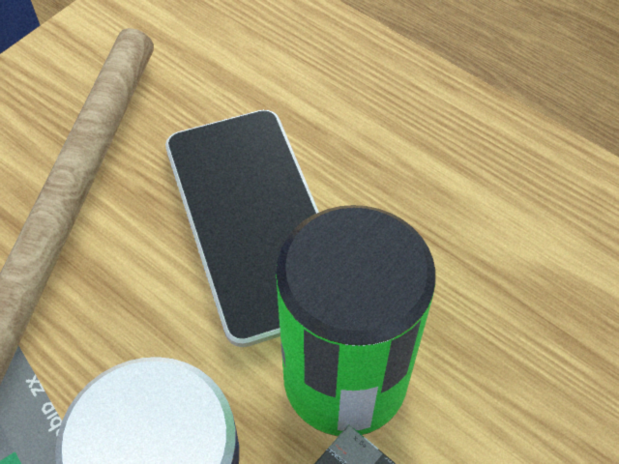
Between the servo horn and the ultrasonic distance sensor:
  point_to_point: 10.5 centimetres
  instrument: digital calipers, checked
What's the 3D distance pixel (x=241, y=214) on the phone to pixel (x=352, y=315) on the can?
17.7 centimetres
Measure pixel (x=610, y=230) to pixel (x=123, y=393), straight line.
29.6 centimetres
